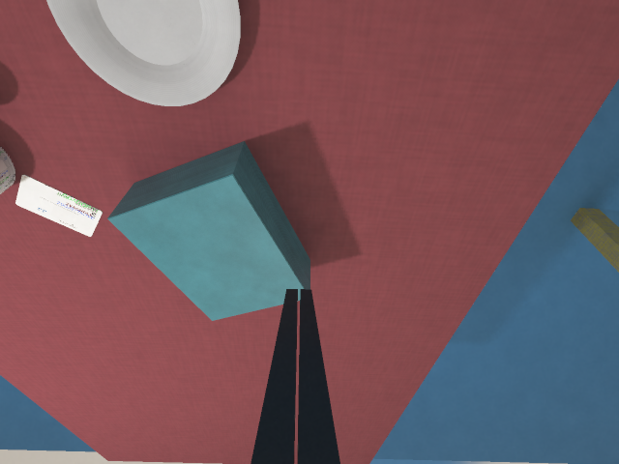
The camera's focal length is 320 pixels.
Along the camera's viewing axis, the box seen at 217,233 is 33 cm out.
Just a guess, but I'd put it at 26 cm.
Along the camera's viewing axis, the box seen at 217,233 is 33 cm out.
